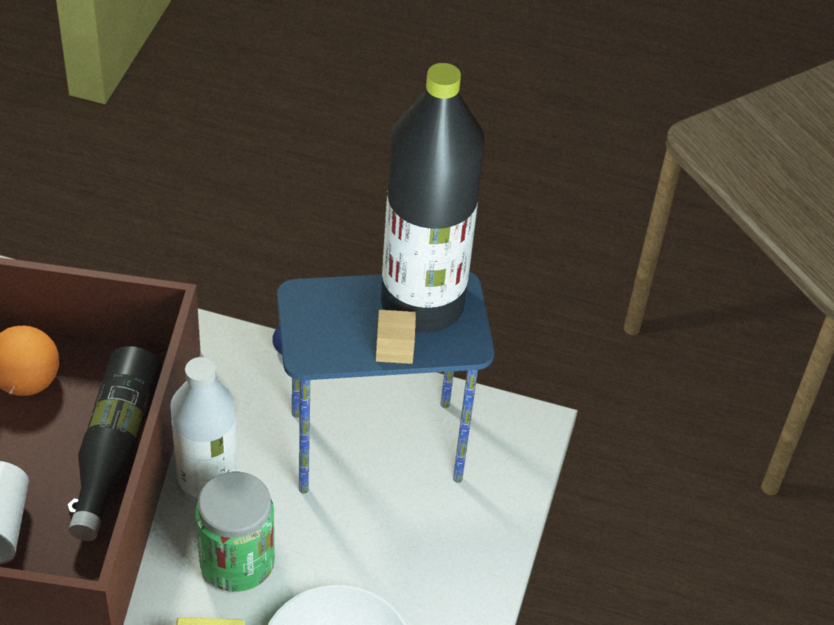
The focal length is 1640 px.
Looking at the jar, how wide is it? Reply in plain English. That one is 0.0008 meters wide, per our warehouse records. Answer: I think there's been a mix-up: it looks like 0.08 meters, not 0.0008 meters.
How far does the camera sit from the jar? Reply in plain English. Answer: It's 1.64 meters away.
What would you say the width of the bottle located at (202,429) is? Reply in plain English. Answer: Just about 0.06 meters.
